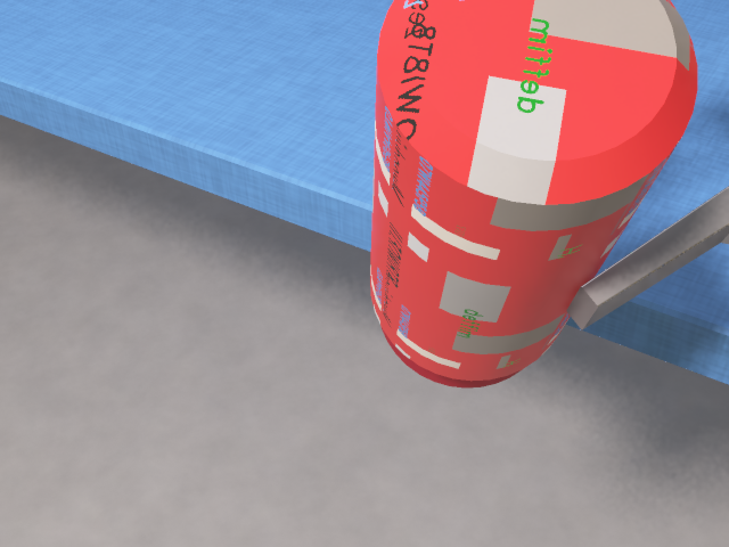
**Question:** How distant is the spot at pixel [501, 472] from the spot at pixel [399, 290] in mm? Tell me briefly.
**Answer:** About 969 millimetres, straight-line.

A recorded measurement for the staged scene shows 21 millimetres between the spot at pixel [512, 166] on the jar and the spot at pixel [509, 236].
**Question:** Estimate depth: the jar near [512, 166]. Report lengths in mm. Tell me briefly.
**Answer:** The camera is 179 millimetres from the jar near [512, 166].

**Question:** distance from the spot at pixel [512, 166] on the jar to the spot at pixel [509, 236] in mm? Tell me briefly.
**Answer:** From what you told me, 21 millimetres.

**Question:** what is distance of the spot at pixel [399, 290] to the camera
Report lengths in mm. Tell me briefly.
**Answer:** 257 millimetres from the camera.

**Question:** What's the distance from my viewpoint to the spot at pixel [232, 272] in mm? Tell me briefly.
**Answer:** The depth is 1498 millimetres.

